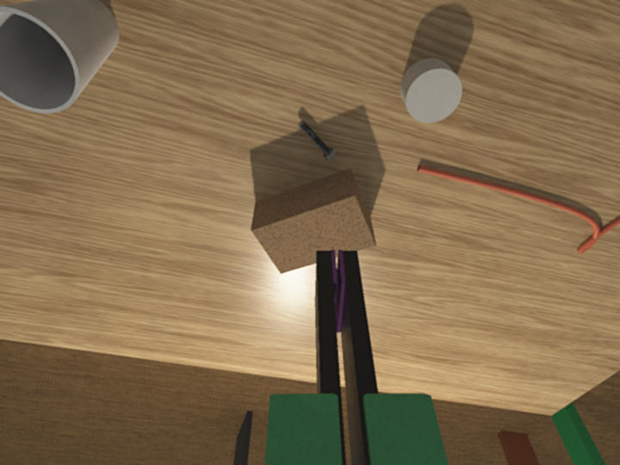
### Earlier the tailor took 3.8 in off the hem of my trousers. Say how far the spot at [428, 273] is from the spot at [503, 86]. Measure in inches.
10.4

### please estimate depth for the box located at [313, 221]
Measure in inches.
16.5

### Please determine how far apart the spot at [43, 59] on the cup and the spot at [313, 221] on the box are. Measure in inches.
10.7

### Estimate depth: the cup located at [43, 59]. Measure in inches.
12.3

